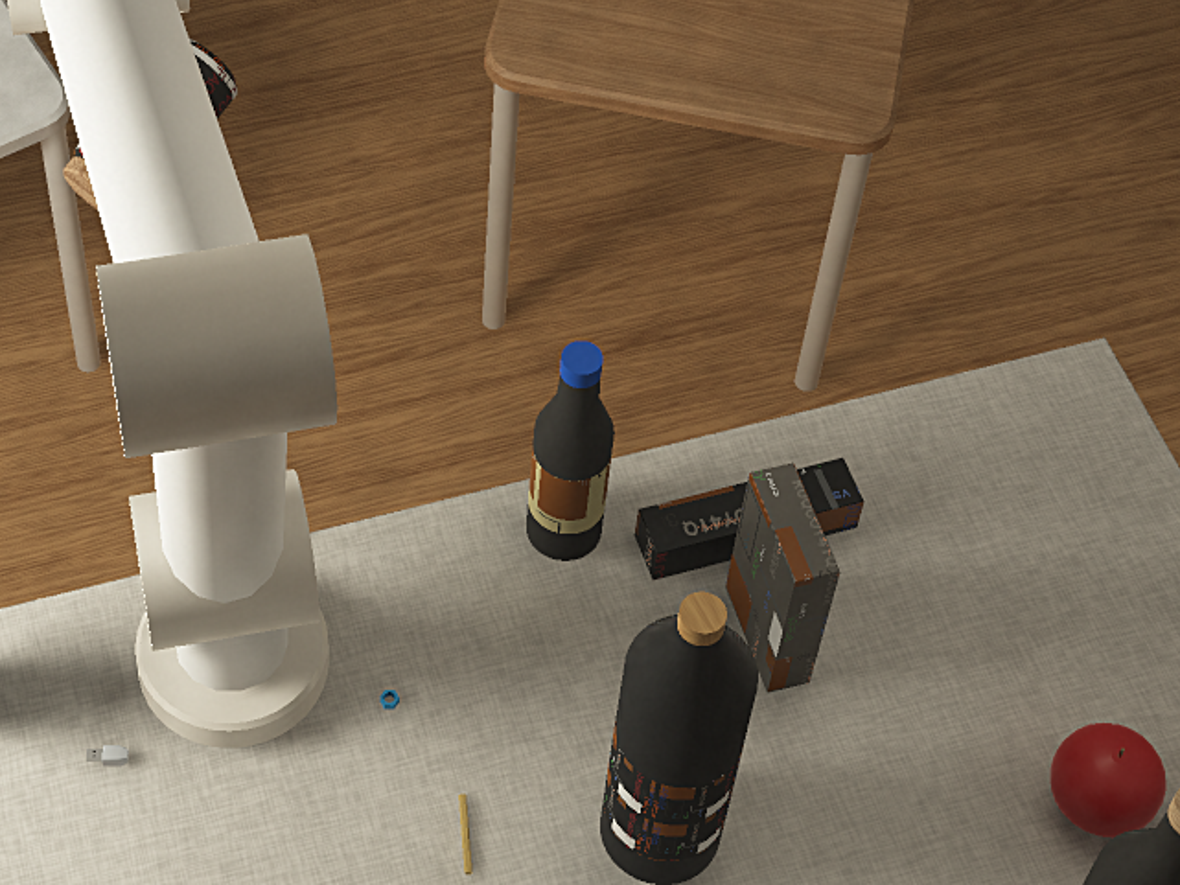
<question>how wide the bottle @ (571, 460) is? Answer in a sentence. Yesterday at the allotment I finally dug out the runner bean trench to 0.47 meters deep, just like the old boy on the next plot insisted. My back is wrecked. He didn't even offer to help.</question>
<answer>My estimate is 0.06 meters.</answer>
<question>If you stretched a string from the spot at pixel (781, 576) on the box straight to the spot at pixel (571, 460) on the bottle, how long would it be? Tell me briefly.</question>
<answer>Roughly 0.18 meters.</answer>
